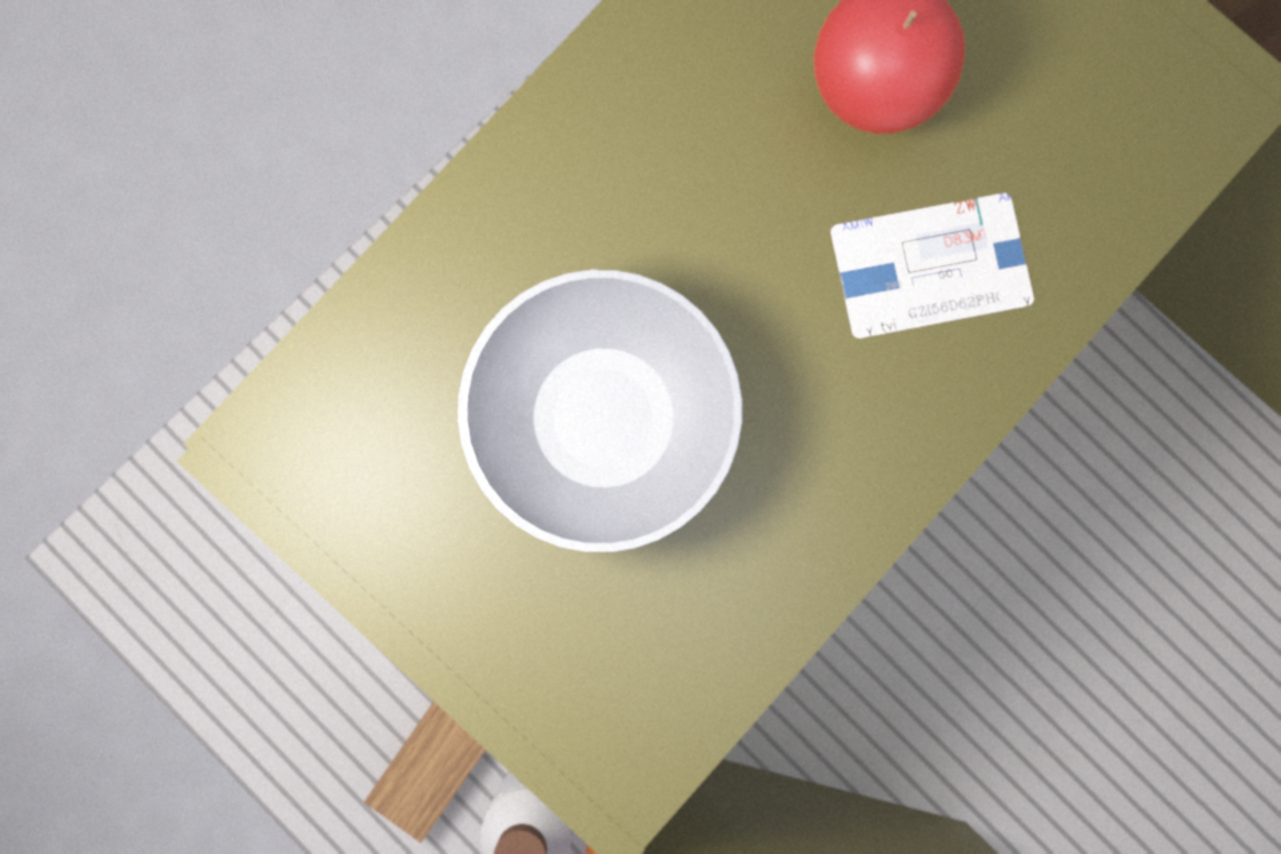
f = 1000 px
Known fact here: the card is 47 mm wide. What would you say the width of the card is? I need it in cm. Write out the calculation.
Actual span ≈ 4.7 cm (as stated)
Answer: 4.7 cm
